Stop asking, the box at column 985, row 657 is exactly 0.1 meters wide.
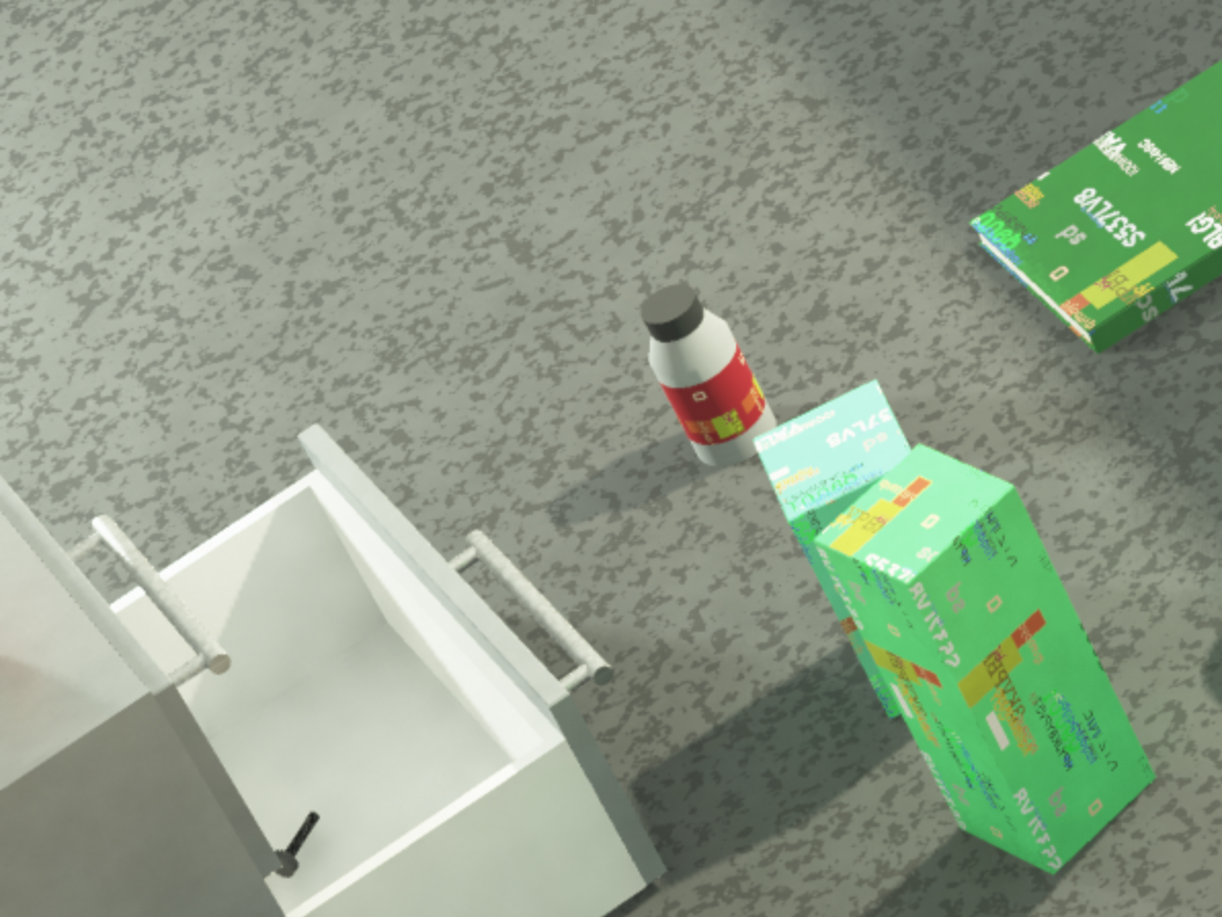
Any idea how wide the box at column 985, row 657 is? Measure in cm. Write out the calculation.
Actual span = 10.0 cm, as given
No estimate is needed, so the answer is 10.0 cm.
